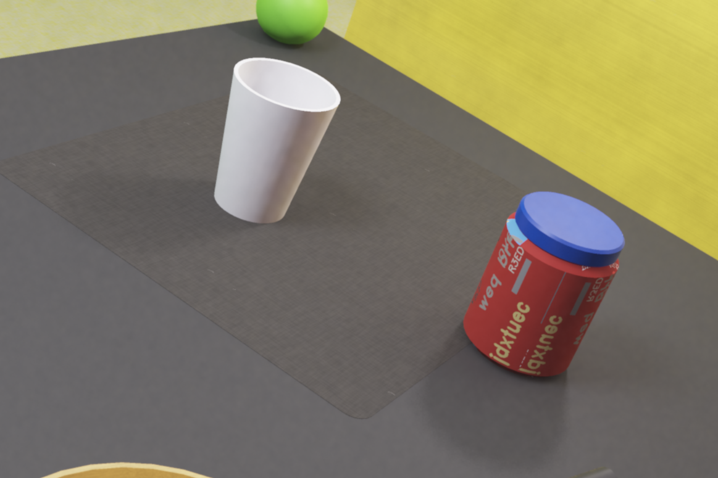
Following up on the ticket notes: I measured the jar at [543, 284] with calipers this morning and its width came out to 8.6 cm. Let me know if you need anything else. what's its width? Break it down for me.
True span = 8.6 cm, as given
Answer: 8.6 cm
